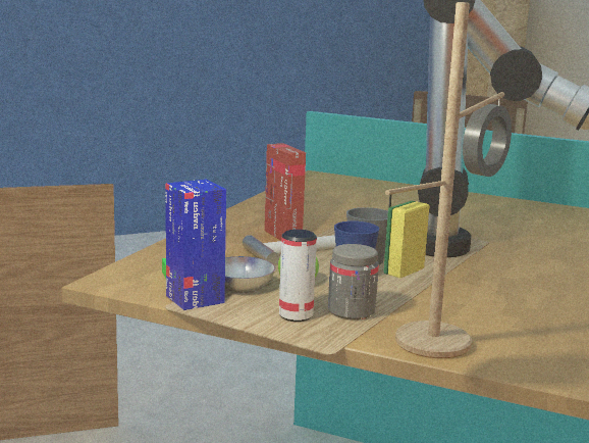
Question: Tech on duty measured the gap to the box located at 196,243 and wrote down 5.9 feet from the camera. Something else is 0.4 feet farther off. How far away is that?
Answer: 6.3 feet

